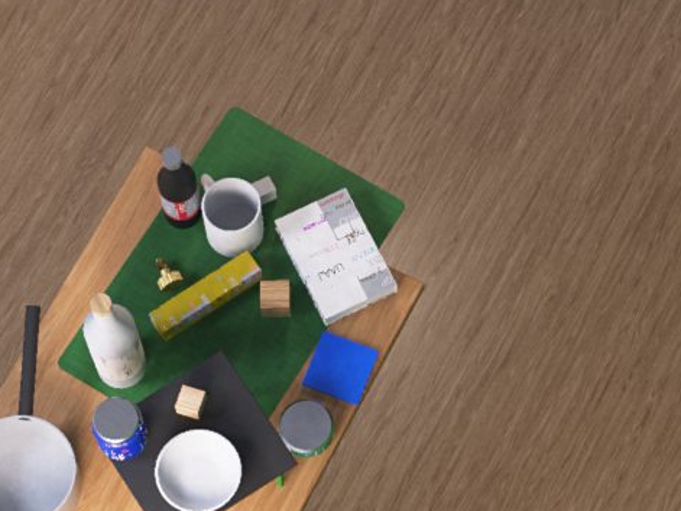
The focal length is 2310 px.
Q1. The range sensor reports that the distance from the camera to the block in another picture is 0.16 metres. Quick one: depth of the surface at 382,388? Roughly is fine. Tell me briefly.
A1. That's 4.5 metres.

